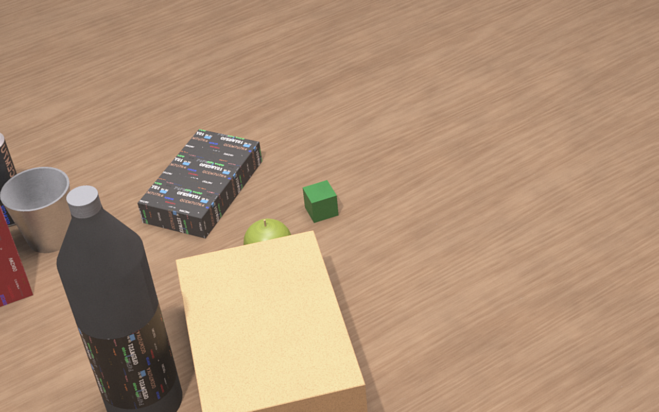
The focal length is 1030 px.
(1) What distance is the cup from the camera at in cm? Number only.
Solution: 140.2
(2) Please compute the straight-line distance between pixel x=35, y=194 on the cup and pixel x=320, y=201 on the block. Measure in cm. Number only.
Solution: 39
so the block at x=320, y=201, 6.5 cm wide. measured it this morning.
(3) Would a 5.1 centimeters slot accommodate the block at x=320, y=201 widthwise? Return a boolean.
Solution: False
